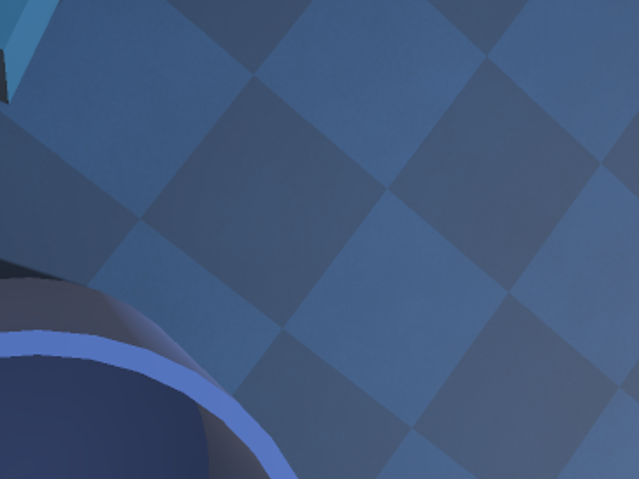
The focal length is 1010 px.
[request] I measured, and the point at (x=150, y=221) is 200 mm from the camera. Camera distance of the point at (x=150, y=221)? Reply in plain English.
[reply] Seen from the camera, the point at (x=150, y=221) lies at a depth of 200 mm.
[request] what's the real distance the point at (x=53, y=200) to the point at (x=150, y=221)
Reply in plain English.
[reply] Measured in 3D, the distance from the point at (x=53, y=200) to the point at (x=150, y=221) is 19 mm.
